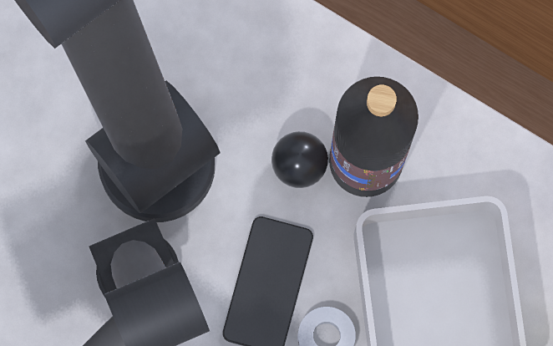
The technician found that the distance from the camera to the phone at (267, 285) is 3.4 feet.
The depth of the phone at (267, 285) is 3.4 feet.
